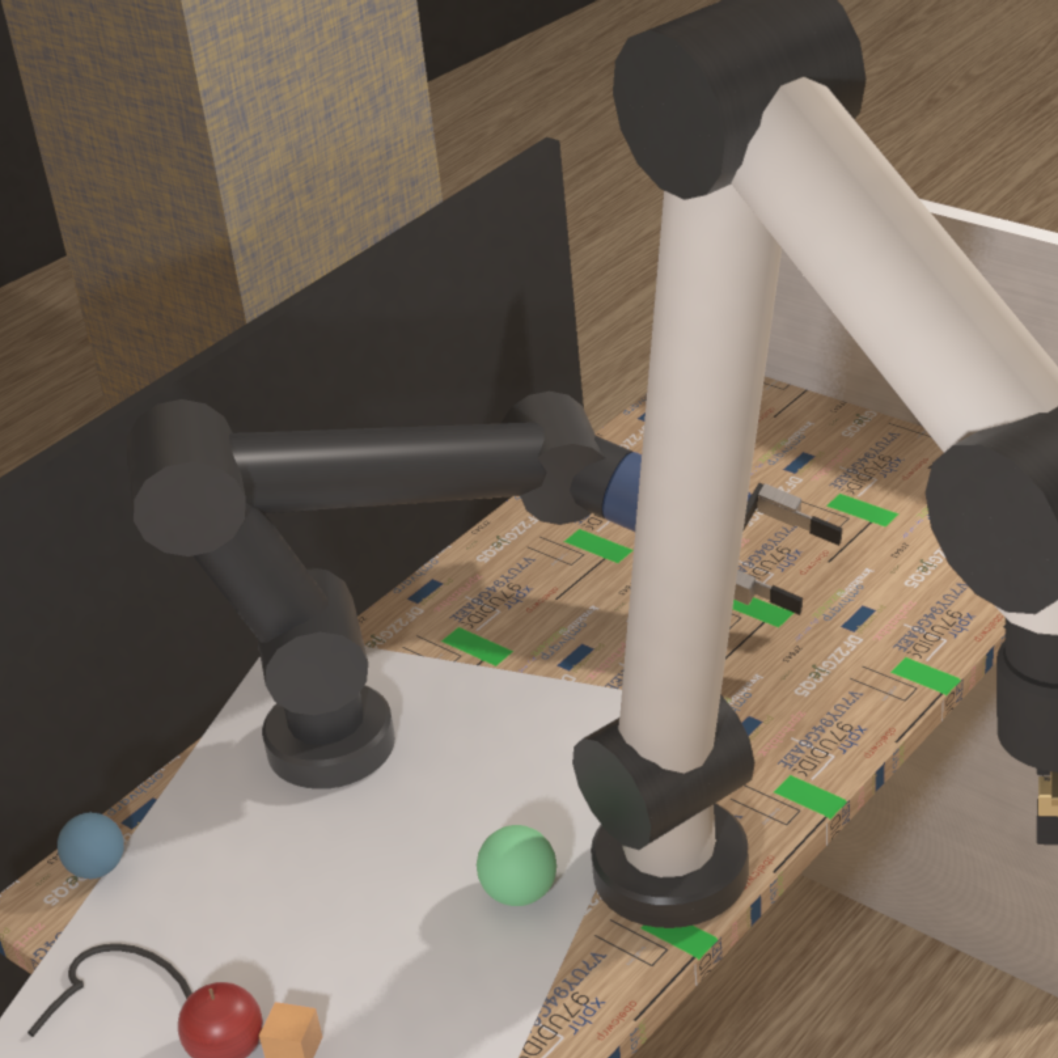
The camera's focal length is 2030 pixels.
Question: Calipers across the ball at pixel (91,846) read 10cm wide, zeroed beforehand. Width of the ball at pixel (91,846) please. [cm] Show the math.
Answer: True size ≈ 10.0 cm (from the question)
Answer: 10.0 cm
